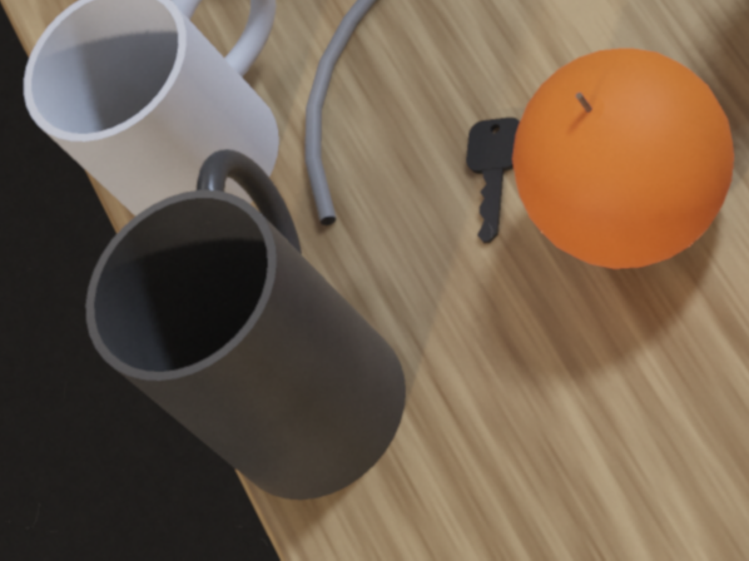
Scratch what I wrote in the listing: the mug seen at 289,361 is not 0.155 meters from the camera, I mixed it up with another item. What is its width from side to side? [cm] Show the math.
Depth ≈ 92.7 cm
Edge pixels: (168, 412), (327, 281)
Apparent size = √((327 − 168)² + (412 − 281)²) = 206 px
Focal length ≈ 2740 px
True size = depth × apparent size / focal length = 92.7 × 206 / 2740 = 7.0 cm
